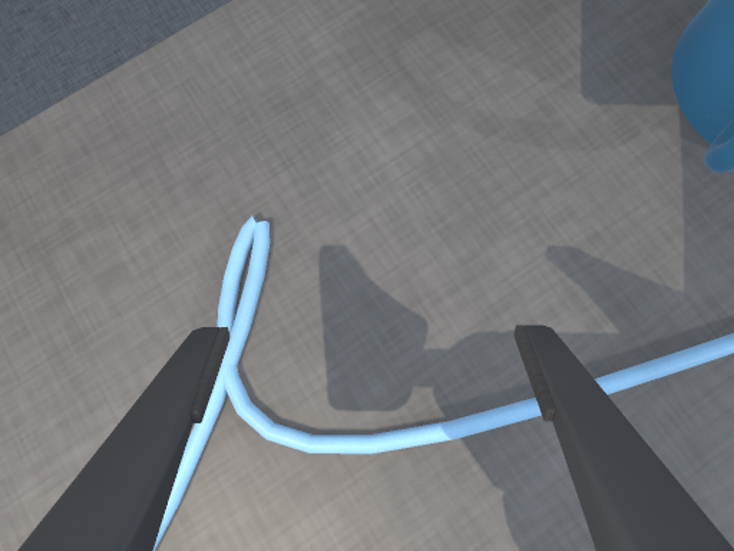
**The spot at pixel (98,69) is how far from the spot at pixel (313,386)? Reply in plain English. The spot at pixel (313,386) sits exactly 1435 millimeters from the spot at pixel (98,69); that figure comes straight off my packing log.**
No need to estimate: it's 1435 millimeters.

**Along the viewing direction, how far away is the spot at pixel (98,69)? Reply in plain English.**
The camera is 1326 millimeters from the spot at pixel (98,69).

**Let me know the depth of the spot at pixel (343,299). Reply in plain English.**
The depth is 261 millimeters.

